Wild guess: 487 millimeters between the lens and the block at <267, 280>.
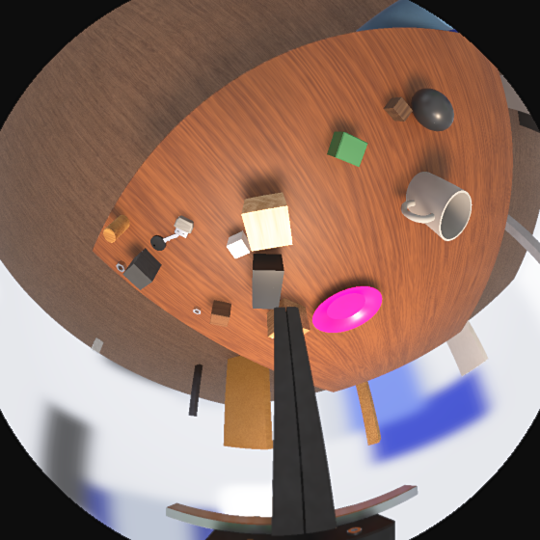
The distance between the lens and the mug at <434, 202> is 170 millimeters.
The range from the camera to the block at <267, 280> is 274 millimeters.
